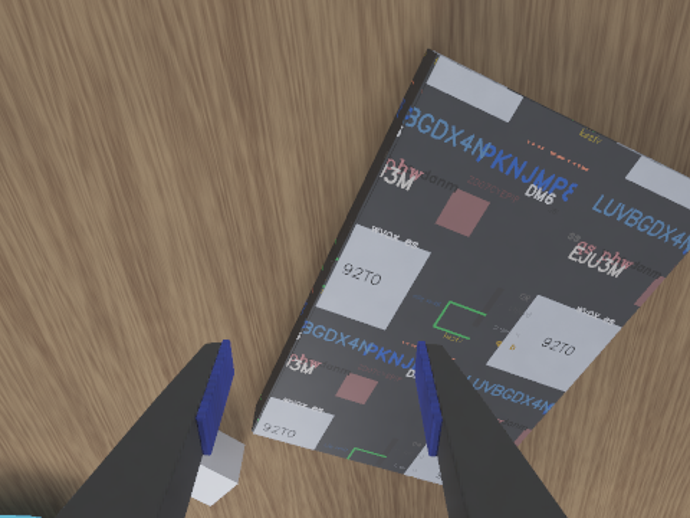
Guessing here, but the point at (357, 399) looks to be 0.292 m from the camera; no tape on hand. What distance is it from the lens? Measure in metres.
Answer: 0.26 m
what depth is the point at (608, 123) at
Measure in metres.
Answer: 0.211 m
